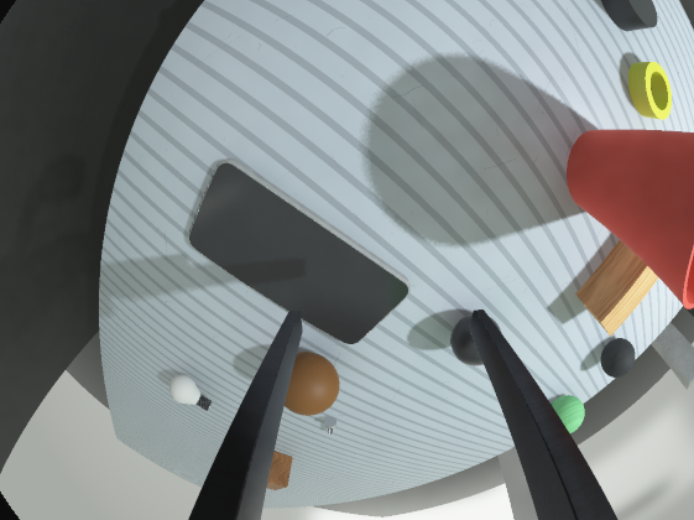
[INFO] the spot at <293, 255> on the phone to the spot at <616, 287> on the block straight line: 0.25 meters
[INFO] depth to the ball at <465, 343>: 0.17 meters
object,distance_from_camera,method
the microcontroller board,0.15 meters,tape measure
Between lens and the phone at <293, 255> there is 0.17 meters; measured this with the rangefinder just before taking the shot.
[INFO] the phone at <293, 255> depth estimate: 0.17 meters
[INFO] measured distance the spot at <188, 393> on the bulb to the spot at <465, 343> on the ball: 0.29 meters
